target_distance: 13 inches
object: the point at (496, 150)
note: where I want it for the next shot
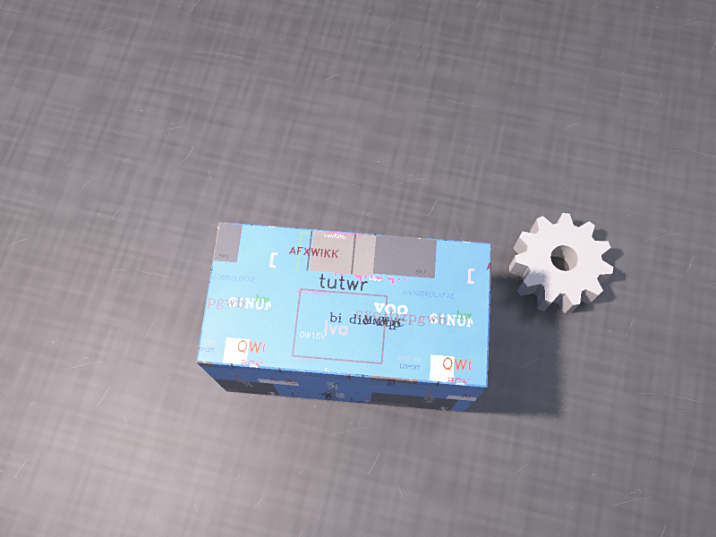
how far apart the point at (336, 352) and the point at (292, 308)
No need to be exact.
Roughly 1 inch.

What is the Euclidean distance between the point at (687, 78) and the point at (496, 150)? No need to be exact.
Just about 5 inches.

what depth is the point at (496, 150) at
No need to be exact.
18 inches.

